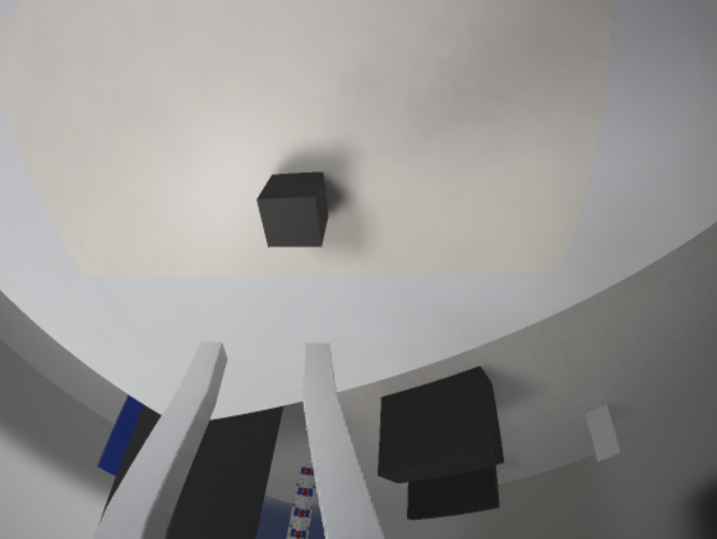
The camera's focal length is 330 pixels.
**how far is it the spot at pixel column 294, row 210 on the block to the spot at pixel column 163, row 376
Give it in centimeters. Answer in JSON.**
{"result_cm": 34.6}

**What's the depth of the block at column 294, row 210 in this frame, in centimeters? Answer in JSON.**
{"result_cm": 16.6}

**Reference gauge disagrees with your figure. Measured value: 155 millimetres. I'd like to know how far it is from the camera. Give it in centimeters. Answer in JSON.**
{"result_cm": 15.5}

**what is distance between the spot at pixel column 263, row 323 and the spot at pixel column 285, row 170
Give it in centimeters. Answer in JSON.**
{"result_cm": 13.6}

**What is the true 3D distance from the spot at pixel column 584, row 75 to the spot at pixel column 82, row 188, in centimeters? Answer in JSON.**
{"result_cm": 32.5}

